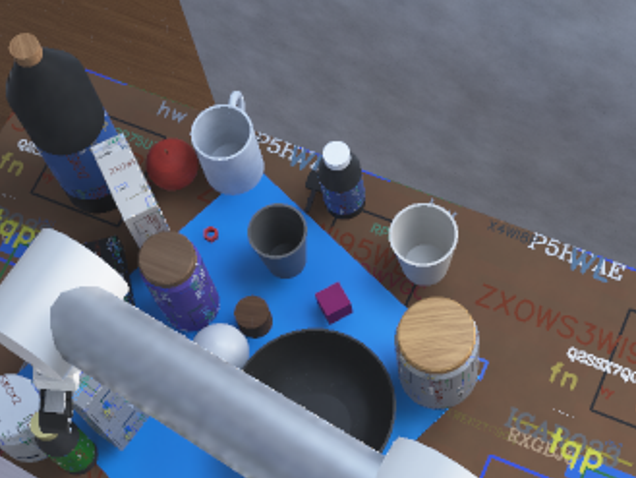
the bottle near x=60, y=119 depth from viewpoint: 4.7 feet
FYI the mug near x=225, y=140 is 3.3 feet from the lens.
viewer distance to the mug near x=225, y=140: 3.3 feet
